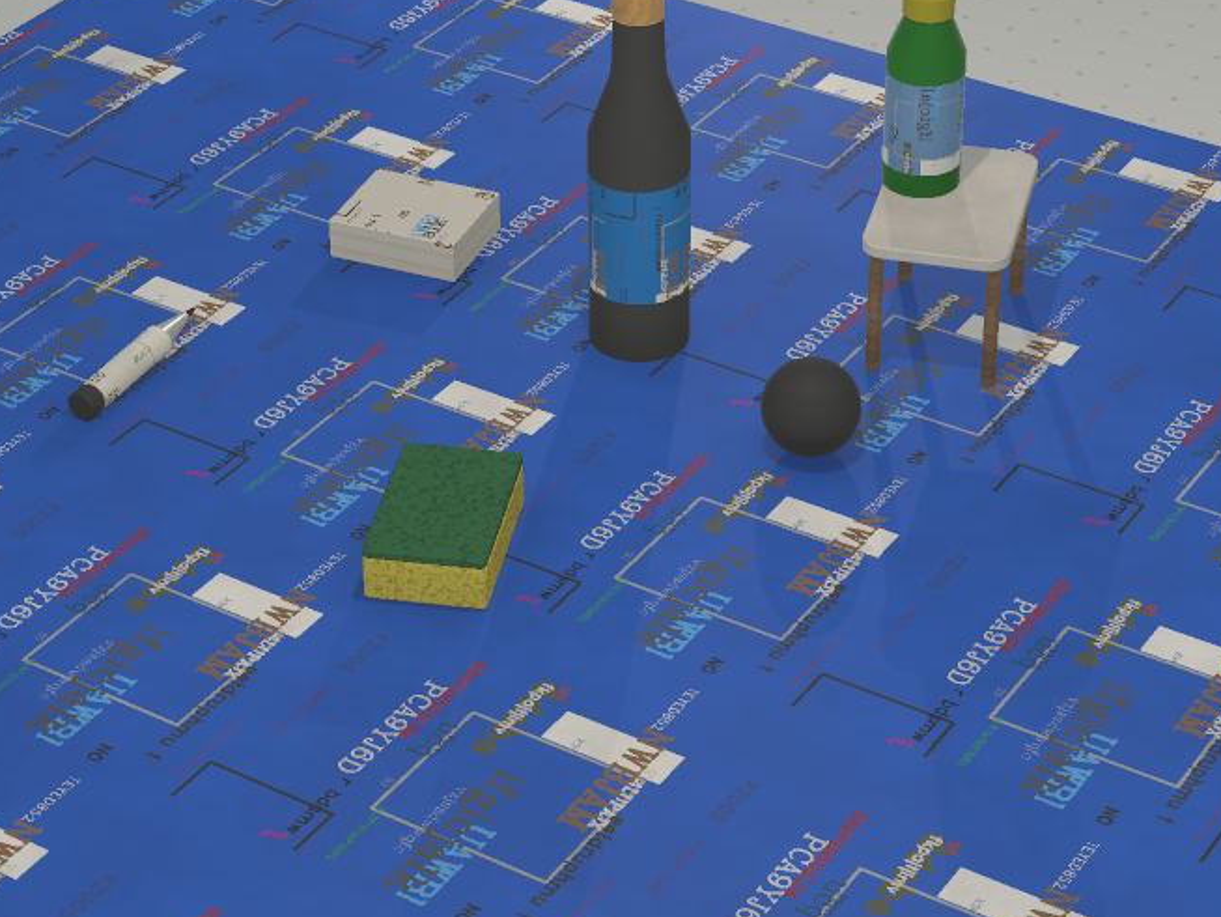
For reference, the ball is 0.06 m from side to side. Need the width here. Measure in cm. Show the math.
True size: about 6.0 cm (given)
No estimate is needed, so the answer is 6.0 cm.
